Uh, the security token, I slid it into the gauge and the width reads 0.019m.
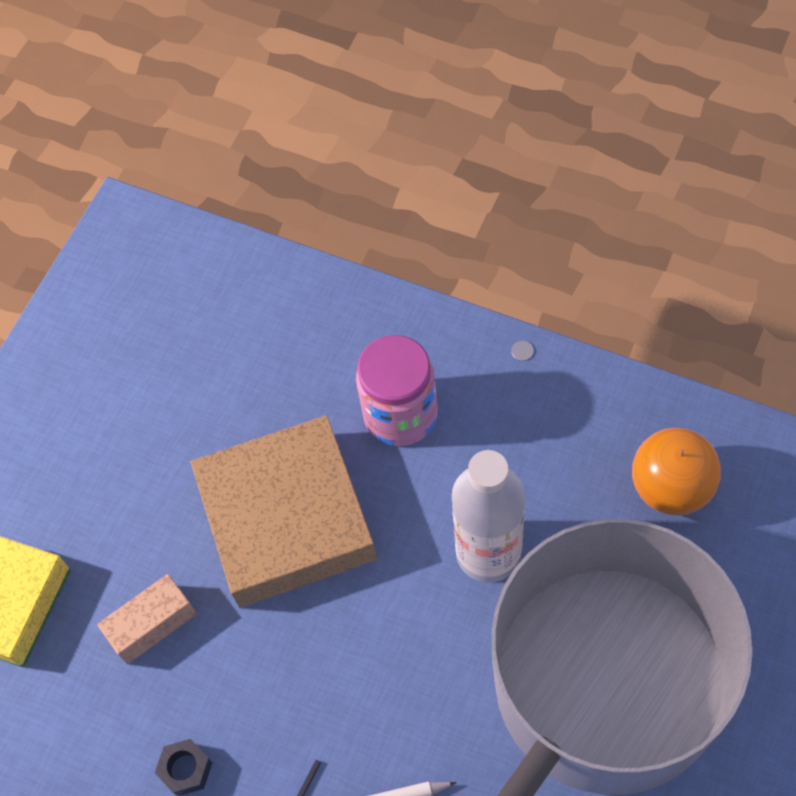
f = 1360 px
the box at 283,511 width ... 0.125m
